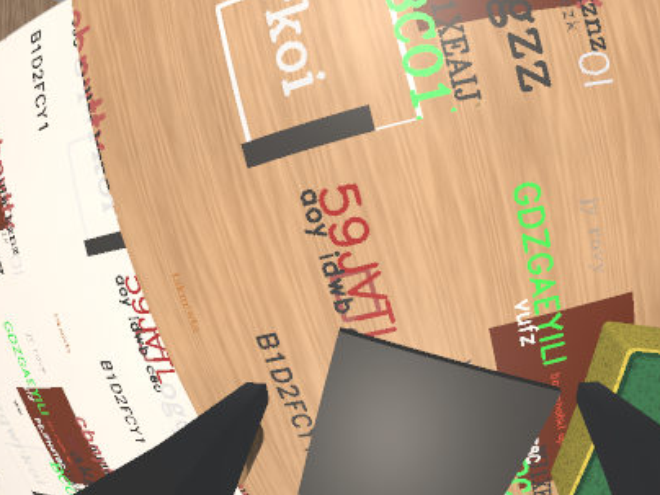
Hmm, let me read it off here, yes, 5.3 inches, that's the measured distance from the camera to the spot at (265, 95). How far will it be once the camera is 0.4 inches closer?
4.9 inches
